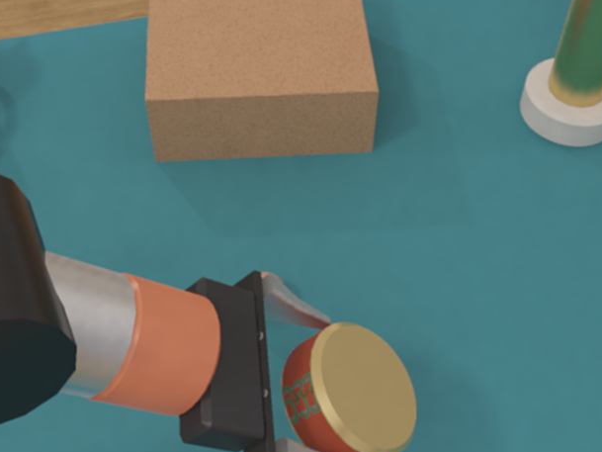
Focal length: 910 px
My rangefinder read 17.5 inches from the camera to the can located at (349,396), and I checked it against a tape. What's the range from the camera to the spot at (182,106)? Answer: The camera is 26.5 inches from the spot at (182,106).
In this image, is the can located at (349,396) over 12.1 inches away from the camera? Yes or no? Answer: Yes
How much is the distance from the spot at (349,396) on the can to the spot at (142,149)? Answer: I get 13.8 inches.
